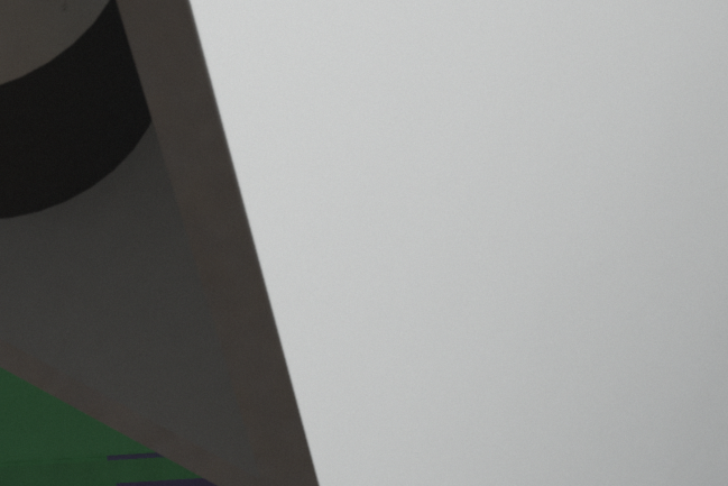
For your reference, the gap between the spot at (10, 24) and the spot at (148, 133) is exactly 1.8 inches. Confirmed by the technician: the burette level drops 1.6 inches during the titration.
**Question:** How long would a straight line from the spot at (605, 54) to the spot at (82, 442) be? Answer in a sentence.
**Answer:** The segment joining the spot at (605, 54) and the spot at (82, 442) has a length of 10.4 inches.

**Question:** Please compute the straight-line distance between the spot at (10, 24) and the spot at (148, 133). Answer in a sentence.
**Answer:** The 3D distance between the spot at (10, 24) and the spot at (148, 133) comes to 1.8 inches.

